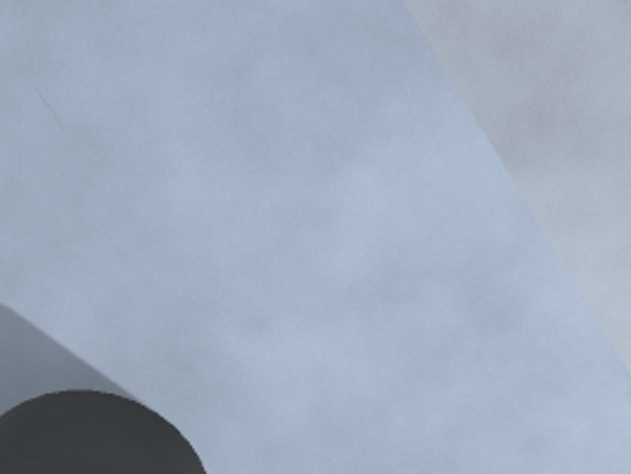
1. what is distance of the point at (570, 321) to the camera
26.7 cm
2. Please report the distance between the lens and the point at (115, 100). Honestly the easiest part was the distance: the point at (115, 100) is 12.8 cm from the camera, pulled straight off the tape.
12.8 cm
